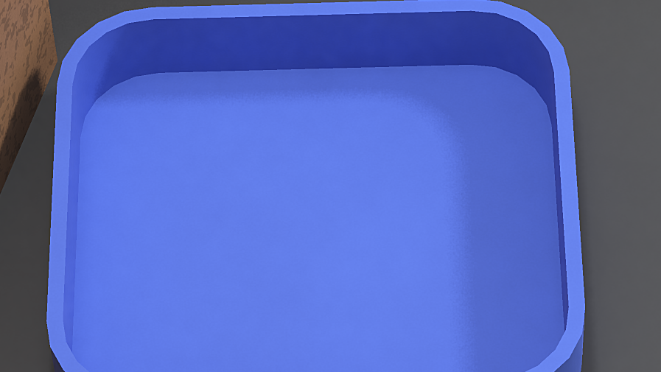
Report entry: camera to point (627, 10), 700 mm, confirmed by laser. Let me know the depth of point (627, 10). 700 mm
